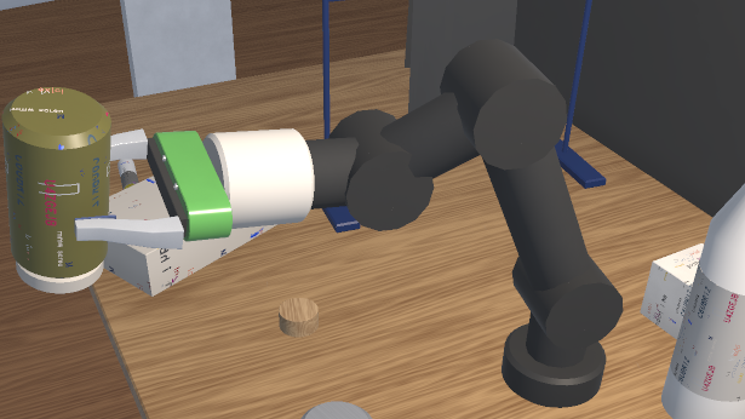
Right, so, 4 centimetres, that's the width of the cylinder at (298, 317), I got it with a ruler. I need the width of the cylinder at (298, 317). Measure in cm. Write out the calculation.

True span ≈ 4.0 cm (your figure)
So the width is 4.0 cm.
